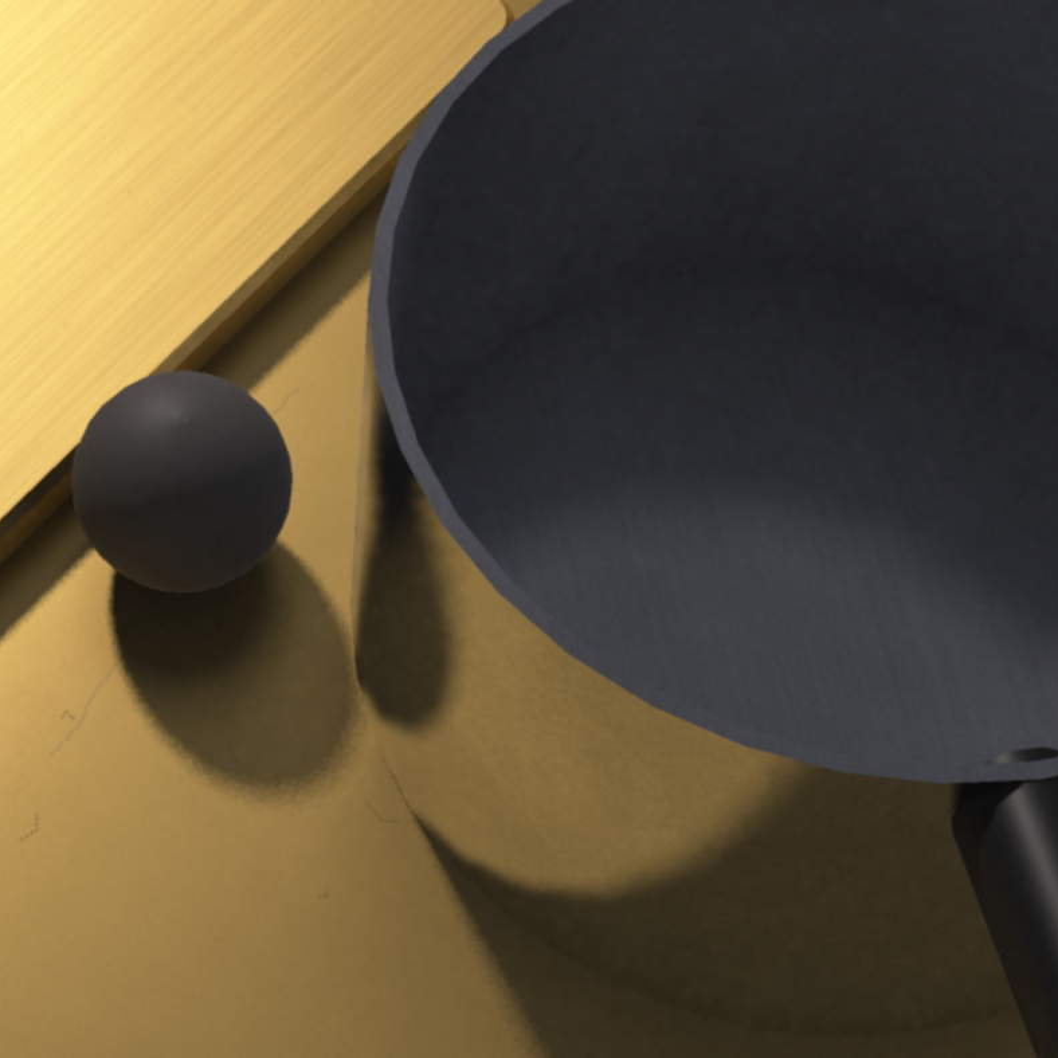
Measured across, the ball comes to 39 millimetres.
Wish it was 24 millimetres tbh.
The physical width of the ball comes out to 39 millimetres.
